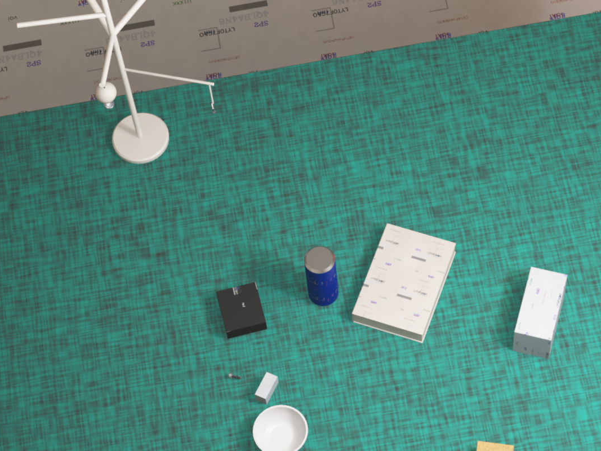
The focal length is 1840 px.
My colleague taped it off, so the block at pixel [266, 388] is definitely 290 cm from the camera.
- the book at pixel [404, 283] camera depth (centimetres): 296
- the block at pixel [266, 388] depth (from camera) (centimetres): 290
